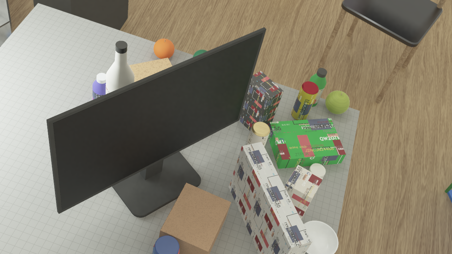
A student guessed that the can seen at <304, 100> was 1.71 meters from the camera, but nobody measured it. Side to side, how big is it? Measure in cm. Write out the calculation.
Distance from the camera: about 171.8 cm
Opposite edges: (296, 97), (312, 104)
Size in the image = sqrt((312 - 296)^2 + (104 - 97)^2) = 17 px
Focal length: about 560 px
True size = distance from the camera * size in the image / focal length = 171.8 * 17 / 560 = 5.2 cm
